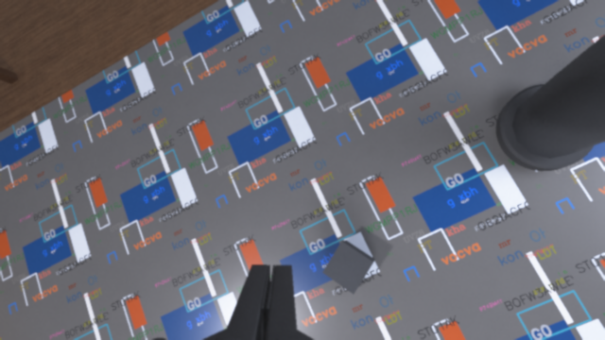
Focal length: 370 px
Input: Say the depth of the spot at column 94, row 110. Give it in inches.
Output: Close to 21 inches.
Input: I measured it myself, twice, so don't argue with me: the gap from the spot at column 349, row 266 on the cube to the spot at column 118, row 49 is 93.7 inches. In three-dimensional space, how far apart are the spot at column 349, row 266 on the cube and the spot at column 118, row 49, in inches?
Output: It comes to 93.7 inches.
